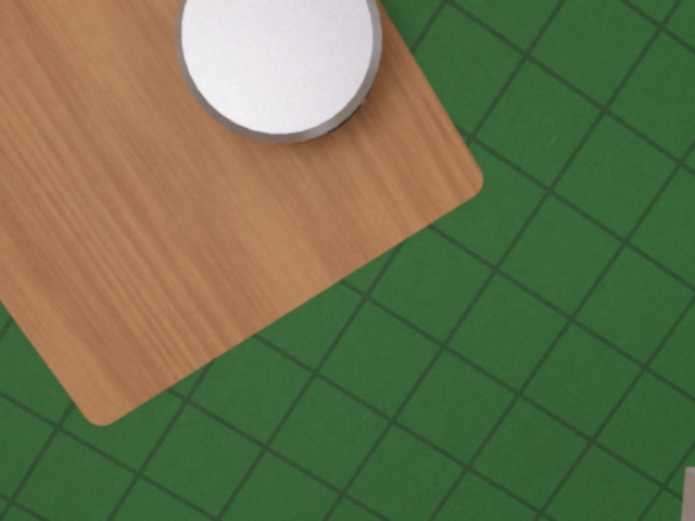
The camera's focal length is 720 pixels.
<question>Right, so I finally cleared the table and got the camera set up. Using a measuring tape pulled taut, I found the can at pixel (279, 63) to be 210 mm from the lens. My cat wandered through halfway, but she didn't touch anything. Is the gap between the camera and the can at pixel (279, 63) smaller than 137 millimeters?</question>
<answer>No</answer>
